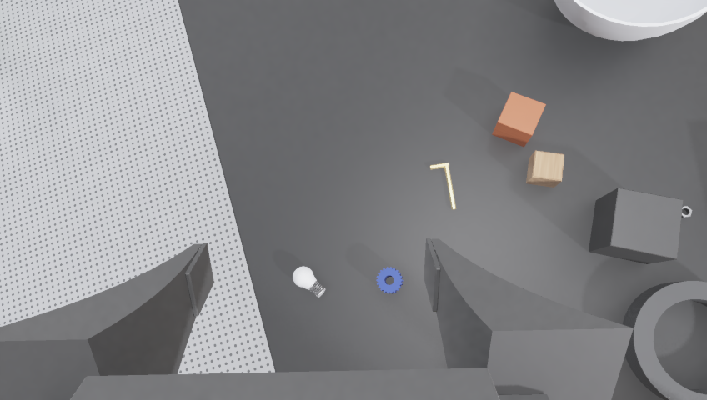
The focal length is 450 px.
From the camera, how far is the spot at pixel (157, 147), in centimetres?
It's about 136.9 cm away.
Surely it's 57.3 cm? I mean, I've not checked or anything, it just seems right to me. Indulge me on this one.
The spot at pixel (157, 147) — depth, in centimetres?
Estimated at 136.9 cm.
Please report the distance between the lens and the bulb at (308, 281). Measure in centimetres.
43.4 cm, roughly.
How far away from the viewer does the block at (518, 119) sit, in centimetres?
Close to 42.3 cm.
